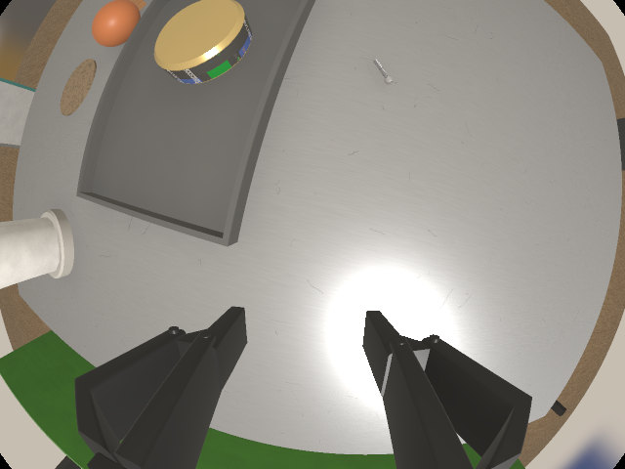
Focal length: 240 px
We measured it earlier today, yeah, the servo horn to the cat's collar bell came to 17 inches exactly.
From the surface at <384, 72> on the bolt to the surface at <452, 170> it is 4 inches.
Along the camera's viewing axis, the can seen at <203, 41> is 5 inches out.
